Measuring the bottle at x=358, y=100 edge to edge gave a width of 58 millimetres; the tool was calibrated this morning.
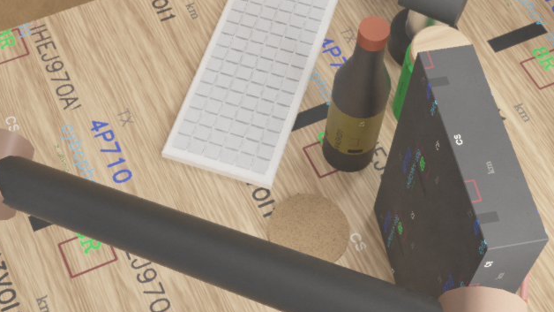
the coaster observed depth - 1140 millimetres
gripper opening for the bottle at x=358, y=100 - 58 millimetres
